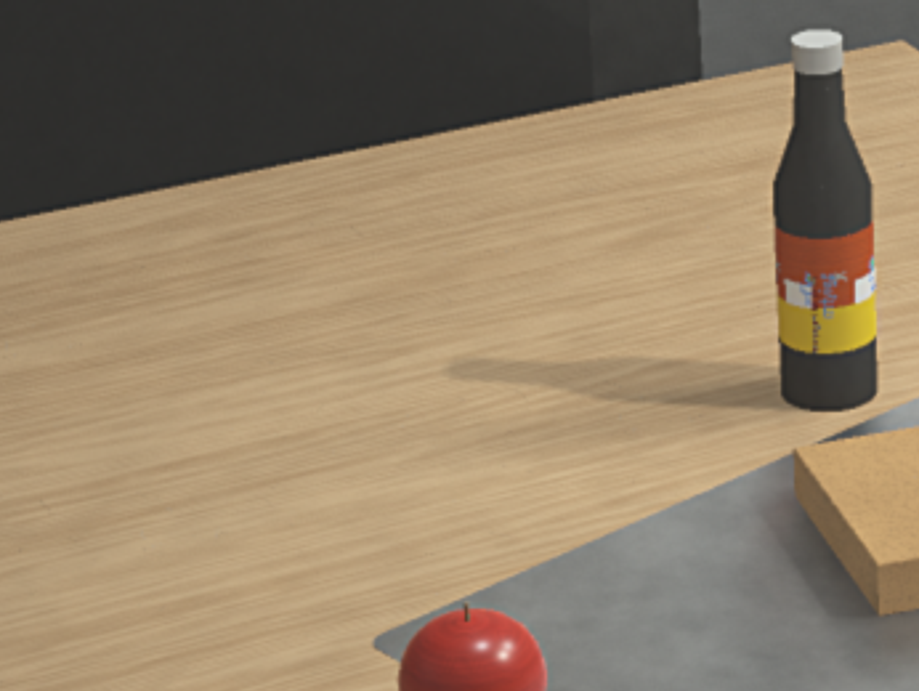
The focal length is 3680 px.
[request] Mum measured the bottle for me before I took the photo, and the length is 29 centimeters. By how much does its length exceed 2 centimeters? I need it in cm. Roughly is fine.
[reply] 27 centimeters
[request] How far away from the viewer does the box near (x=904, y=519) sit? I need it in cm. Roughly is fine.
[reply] 251 centimeters
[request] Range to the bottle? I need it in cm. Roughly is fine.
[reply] 270 centimeters
